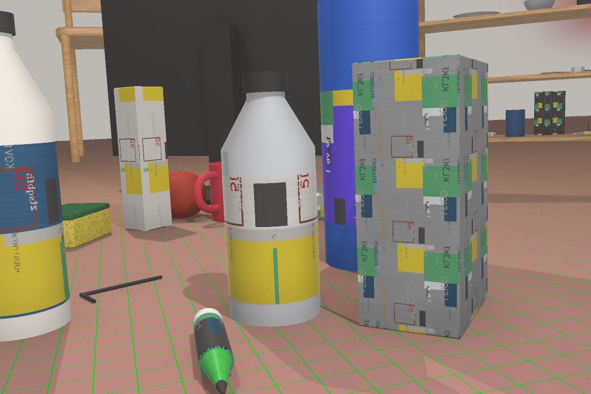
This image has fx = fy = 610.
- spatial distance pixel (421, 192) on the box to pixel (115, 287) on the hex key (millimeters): 273
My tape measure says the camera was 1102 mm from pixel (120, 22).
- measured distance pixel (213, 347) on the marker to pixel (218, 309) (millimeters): 119
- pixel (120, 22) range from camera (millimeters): 1102
